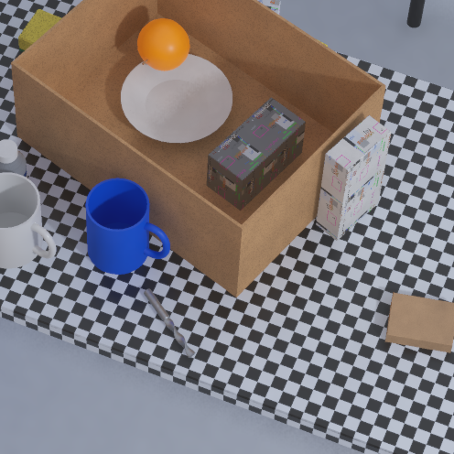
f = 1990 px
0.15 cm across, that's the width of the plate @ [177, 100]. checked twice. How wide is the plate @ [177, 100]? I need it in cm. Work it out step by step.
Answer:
0.15 cm can't be right, so I'll go by the picture.
Depth ≈ 280.7 cm
Edge pixels: (123, 108), (230, 91)
Span in the image = sqrt((230 - 123)^2 + (108 - 91)^2) = 108 px
Actual span = depth * span in the image / focal length = 280.7 * 108 / 1990 = 15.2 cm
